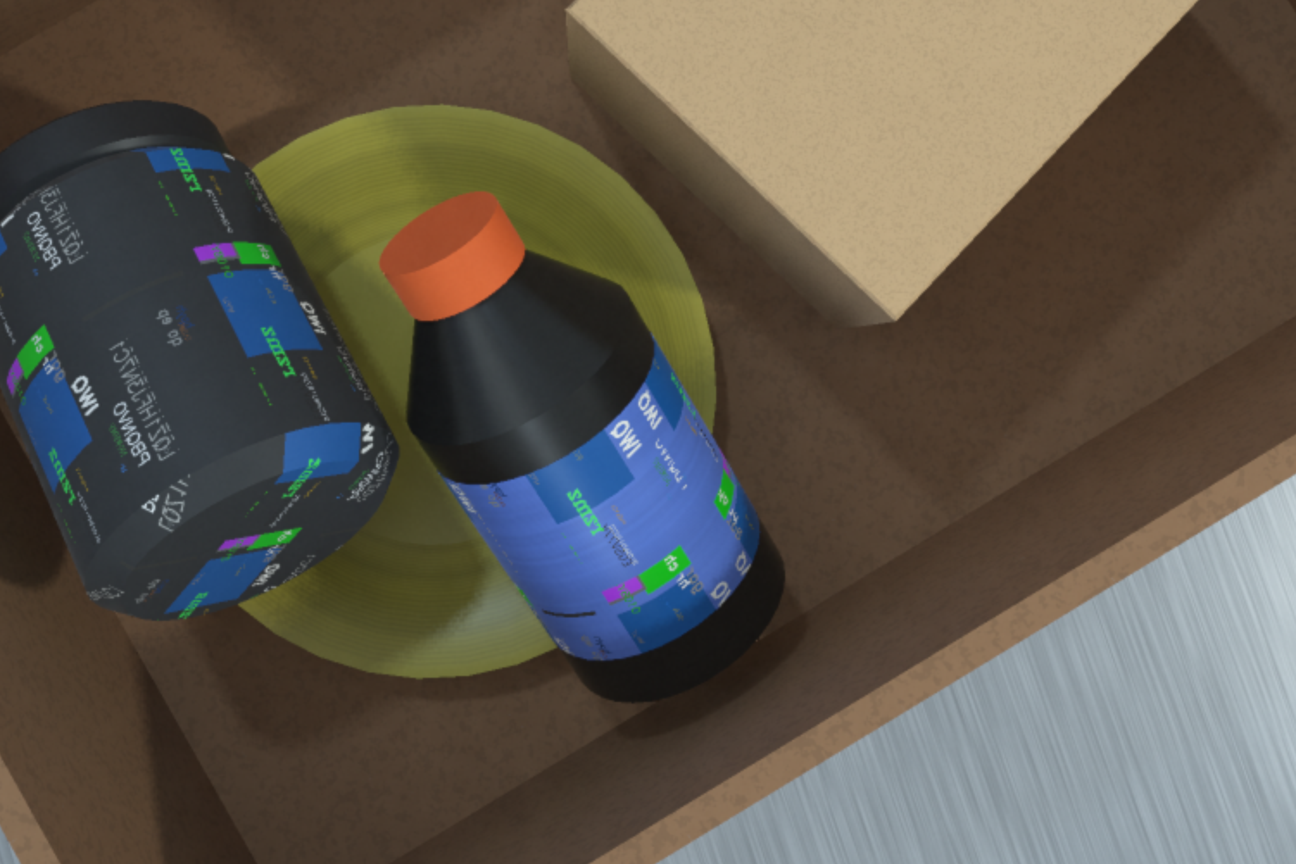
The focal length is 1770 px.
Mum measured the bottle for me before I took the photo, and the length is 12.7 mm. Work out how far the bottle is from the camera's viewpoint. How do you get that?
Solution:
12.7 mm can't be right, so I'll go by the picture.
Physical size ≈ 12.7 cm
Edges: (421, 216), (724, 669)
Apparent size = √((724 − 421)² + (669 − 216)²) = 545 px
Depth = focal length × physical size / apparent size = 1770 × 12.7 / 545 = 41.2 cm
